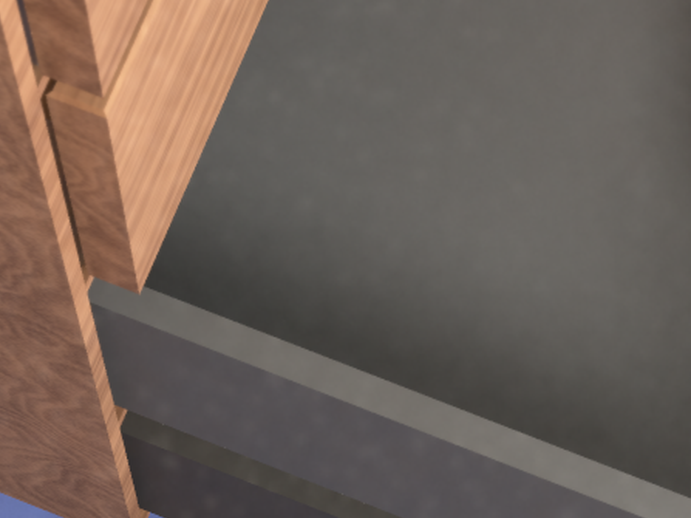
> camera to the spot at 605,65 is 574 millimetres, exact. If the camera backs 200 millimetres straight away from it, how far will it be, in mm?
774 millimetres
